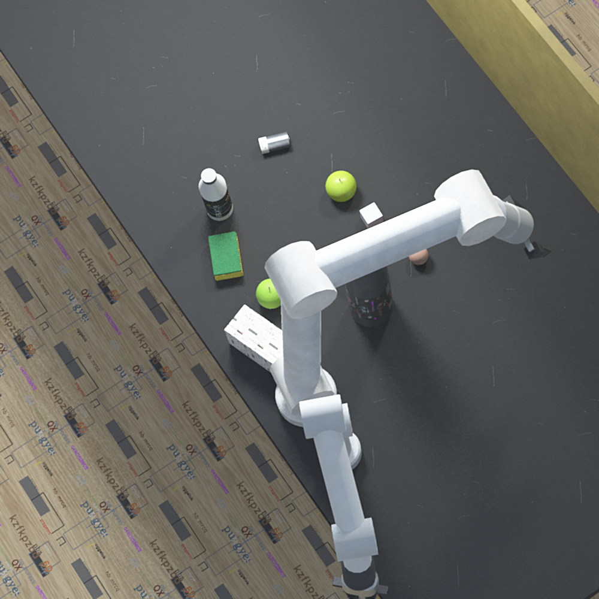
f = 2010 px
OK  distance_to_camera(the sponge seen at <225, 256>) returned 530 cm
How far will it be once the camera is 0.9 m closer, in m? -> 4.4
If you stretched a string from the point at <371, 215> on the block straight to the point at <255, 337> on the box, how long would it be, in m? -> 0.47
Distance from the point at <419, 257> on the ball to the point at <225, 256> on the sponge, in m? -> 0.51
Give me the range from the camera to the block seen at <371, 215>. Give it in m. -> 5.3
